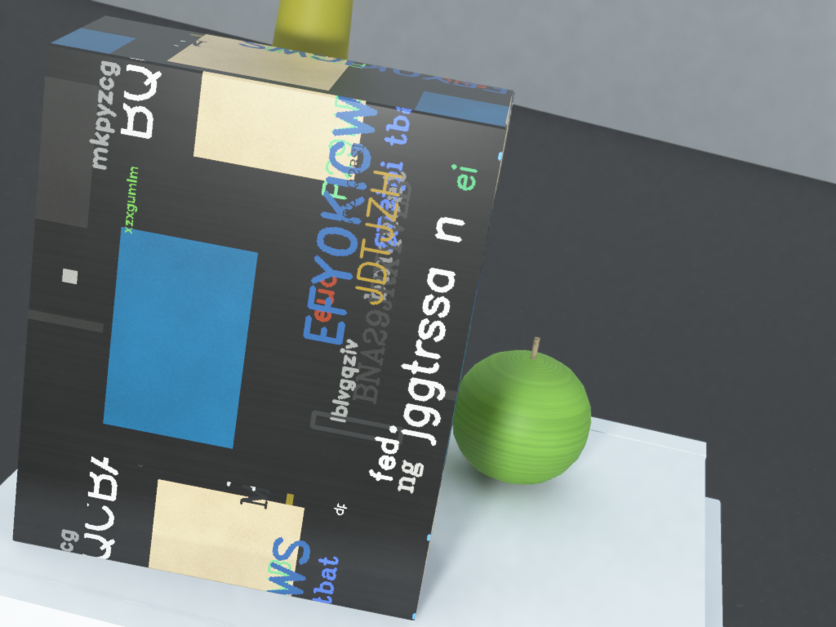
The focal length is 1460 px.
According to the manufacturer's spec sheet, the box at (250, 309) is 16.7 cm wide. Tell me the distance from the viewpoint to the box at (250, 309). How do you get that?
Real size = 16.7 cm, as given
Endpoints: (31, 274), (464, 355)
Apparent size = √((464 - 31)² + (355 - 274)²) = 441 px
Depth = focal length · real size / apparent size = 1460 · 16.7 / 441 = 55.3 cm
